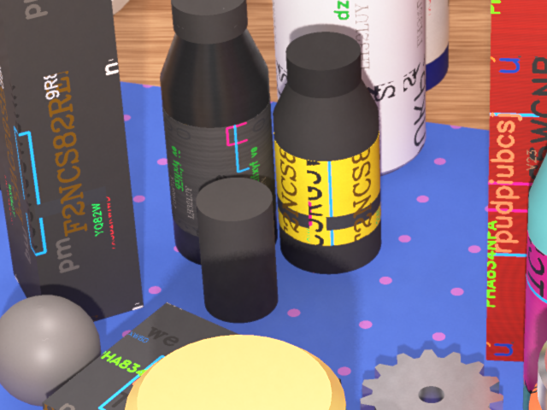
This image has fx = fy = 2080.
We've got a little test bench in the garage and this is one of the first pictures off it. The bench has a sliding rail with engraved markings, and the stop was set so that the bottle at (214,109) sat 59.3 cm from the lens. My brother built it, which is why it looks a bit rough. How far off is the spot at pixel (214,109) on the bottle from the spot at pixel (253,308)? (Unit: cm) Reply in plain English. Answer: I get 5.9 centimetres.
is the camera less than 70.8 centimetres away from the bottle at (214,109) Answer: yes
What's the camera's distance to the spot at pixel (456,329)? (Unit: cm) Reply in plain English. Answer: It's 59.6 centimetres away.
